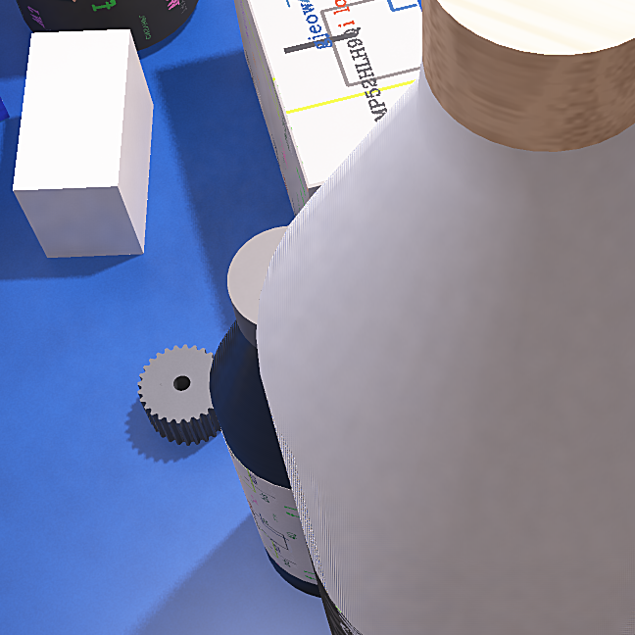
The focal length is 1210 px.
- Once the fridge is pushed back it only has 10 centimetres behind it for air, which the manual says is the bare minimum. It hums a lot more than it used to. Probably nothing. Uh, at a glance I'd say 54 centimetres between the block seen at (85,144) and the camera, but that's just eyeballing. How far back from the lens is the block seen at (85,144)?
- 46 centimetres.
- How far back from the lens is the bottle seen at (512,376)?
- 17 centimetres.
